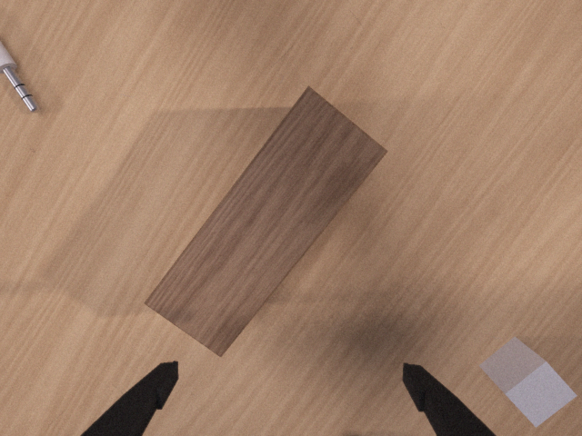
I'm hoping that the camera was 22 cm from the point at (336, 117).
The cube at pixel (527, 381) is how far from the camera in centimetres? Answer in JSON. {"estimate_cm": 23.9}
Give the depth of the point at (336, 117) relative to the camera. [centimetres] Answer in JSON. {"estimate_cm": 17.3}
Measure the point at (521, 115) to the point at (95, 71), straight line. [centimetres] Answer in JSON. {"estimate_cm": 27.8}
